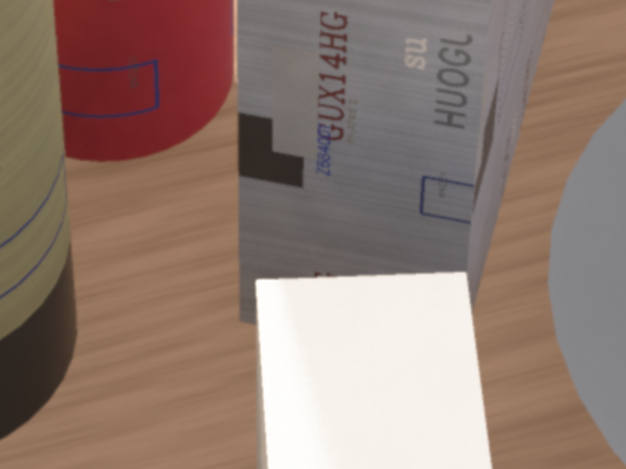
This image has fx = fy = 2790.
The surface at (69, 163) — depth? 78 centimeters
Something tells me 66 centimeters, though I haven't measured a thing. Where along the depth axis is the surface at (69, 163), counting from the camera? 78 centimeters
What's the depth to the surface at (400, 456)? 63 centimeters
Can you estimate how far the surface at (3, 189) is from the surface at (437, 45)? 11 centimeters
